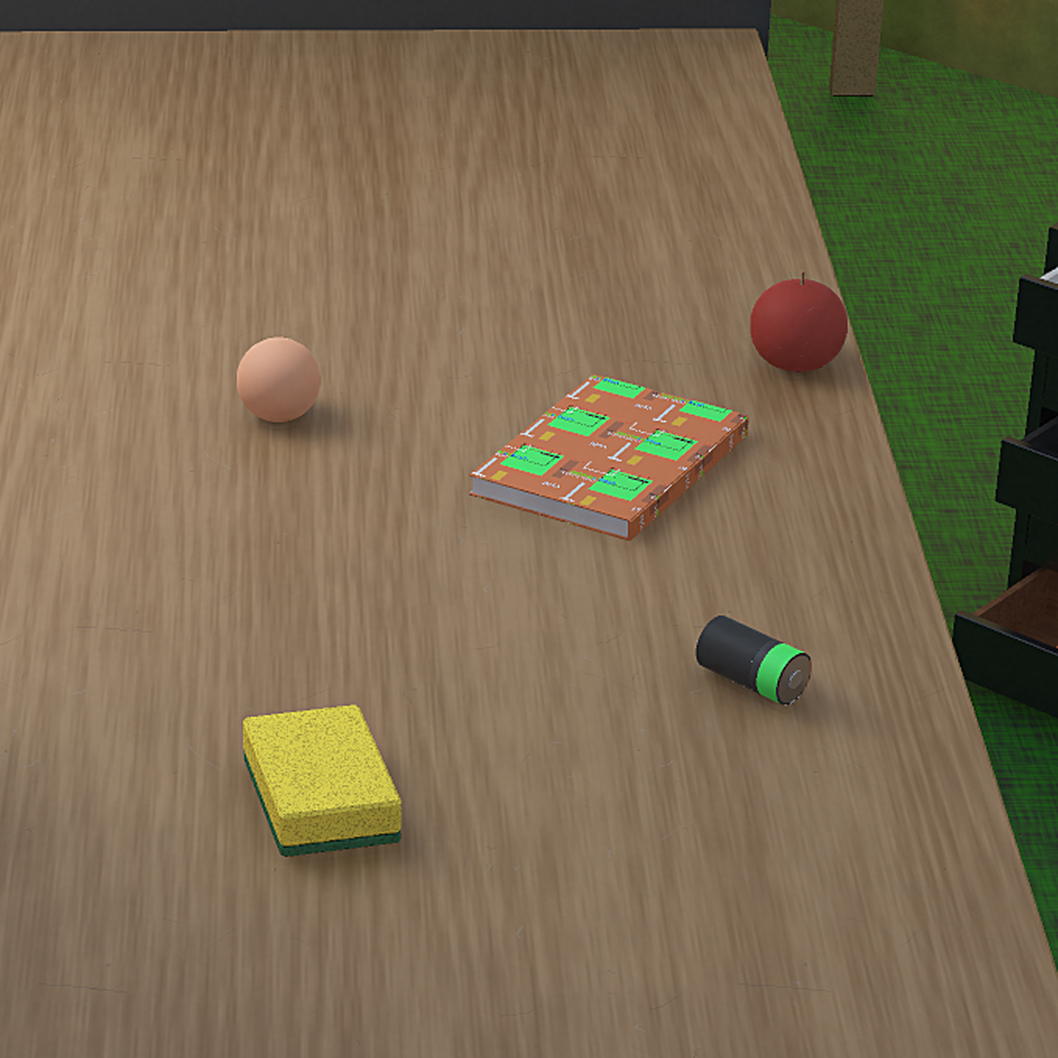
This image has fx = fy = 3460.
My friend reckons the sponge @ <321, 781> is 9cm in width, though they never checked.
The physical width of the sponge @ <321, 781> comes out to 7cm.
